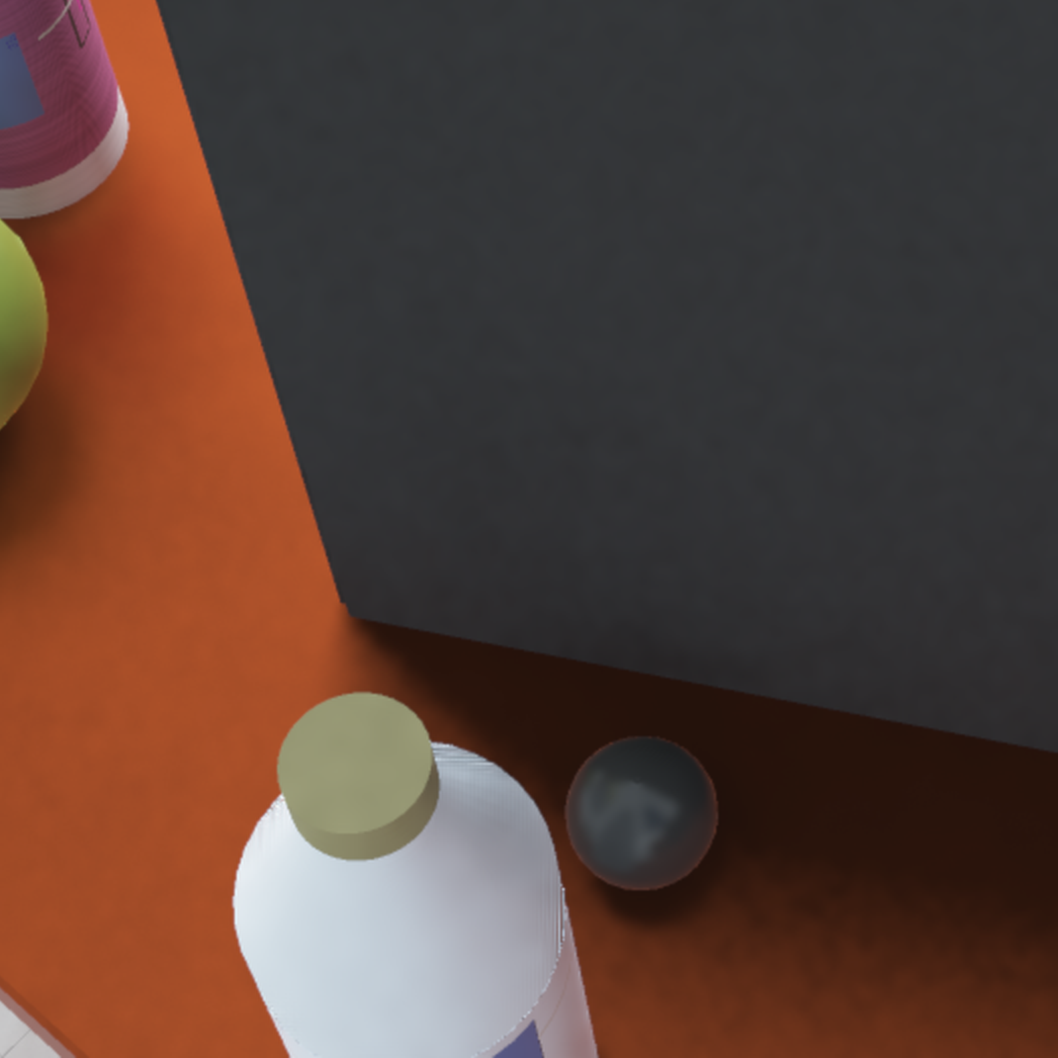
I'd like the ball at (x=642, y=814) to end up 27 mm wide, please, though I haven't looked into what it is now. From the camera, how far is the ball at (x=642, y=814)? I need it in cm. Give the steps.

Actual size ≈ 3.9 cm
Endpoints: (567, 813), (717, 813)
Size in the image = 717 - 567 = 150 px
Focal length ≈ 2830 px
Distance = focal length · actual size / size in the image = 2830 · 3.9 / 150 = 73.6 cm
